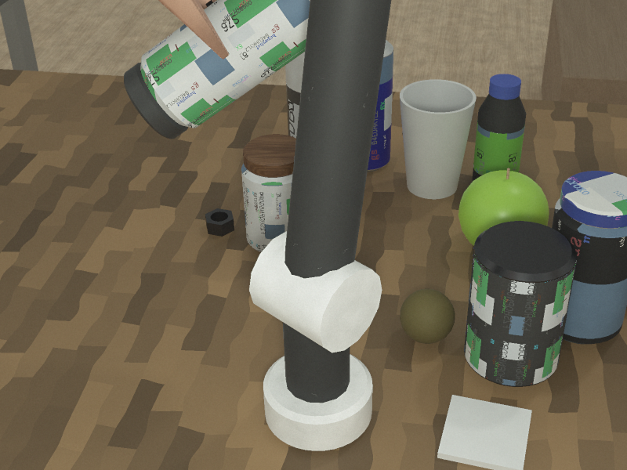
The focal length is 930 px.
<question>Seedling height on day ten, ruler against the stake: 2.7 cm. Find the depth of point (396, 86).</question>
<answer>Somewhere near 312.4 cm.</answer>
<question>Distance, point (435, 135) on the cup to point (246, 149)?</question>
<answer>They're about 18.6 cm apart.</answer>
